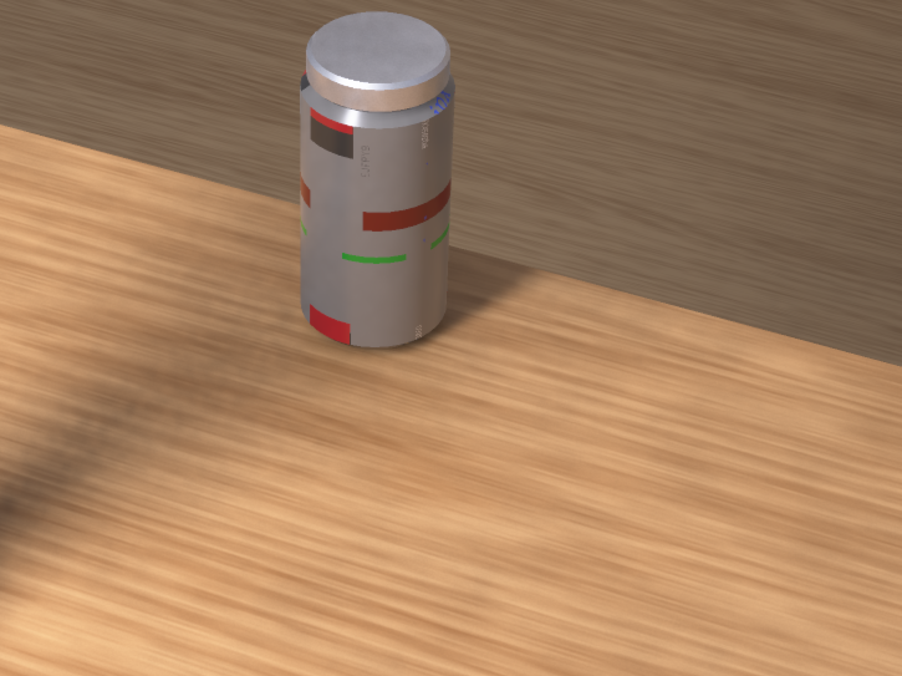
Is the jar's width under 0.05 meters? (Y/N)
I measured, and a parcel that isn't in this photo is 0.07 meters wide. N
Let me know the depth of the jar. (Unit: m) Roughly 1.22 meters
